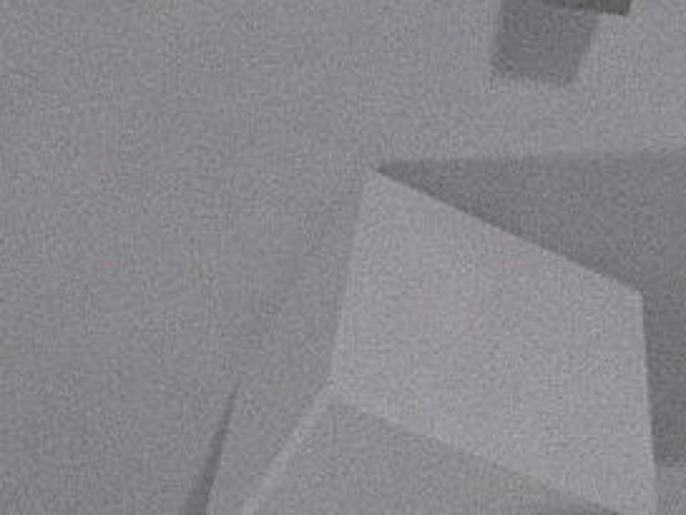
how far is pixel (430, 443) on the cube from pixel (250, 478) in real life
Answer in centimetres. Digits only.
2.1
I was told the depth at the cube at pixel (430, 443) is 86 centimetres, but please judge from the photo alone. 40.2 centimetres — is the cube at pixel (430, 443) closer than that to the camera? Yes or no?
Yes
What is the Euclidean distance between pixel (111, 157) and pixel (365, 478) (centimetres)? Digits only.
4.6
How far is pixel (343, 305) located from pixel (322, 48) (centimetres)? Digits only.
2.7
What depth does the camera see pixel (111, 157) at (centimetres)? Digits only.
15.4
